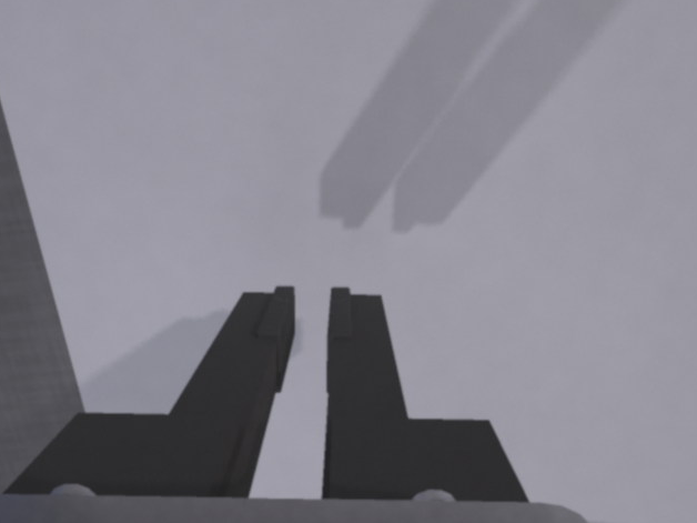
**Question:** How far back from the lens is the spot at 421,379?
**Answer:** 0.154 m

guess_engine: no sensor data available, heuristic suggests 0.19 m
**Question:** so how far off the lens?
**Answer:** 0.154 m

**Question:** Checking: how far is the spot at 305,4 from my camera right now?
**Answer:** 0.122 m

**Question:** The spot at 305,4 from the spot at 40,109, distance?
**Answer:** 0.083 m

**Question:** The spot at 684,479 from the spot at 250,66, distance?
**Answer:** 0.205 m

